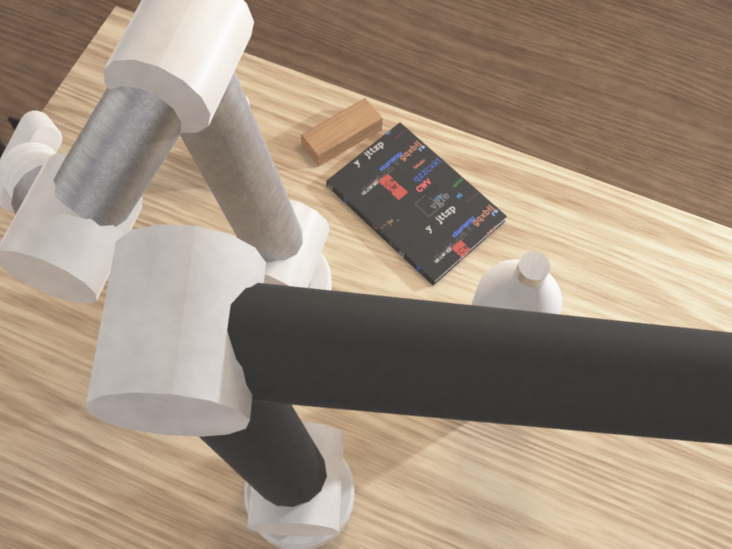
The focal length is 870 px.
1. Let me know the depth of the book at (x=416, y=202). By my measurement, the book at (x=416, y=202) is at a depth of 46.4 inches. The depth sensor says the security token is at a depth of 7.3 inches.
46.4 inches.
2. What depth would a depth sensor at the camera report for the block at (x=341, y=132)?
~47.4 inches.
